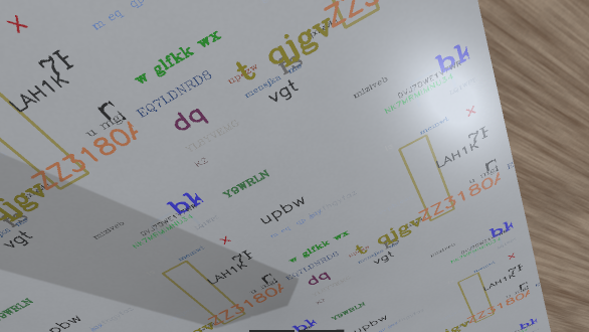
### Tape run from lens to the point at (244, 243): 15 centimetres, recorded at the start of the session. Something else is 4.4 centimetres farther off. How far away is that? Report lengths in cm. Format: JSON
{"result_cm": 19.4}

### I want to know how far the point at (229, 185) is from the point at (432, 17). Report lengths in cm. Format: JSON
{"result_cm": 6.5}

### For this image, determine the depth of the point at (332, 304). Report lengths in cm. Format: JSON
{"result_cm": 18.1}

